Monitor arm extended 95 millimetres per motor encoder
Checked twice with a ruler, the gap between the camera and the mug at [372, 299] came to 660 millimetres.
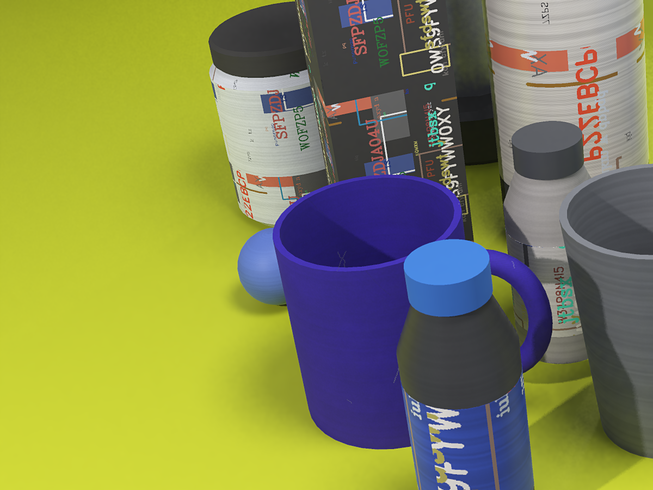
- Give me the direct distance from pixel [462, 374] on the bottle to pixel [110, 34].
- 917 millimetres
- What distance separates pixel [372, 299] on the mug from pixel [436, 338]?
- 89 millimetres
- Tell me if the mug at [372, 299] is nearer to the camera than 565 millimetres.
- No
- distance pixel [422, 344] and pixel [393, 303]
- 83 millimetres
